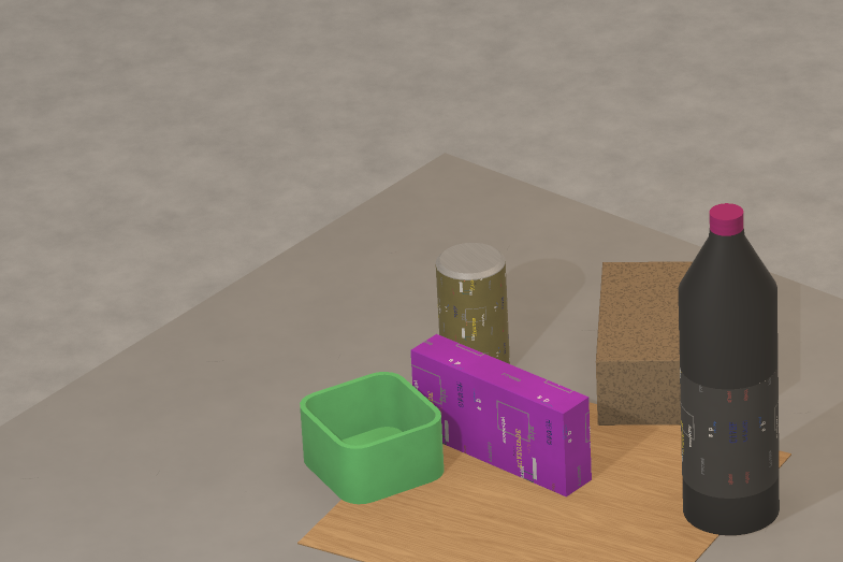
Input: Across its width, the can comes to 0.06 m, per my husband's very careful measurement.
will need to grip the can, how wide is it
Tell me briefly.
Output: 0.06 m
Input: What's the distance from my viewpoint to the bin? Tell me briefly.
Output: The camera is 4.24 m from the bin.
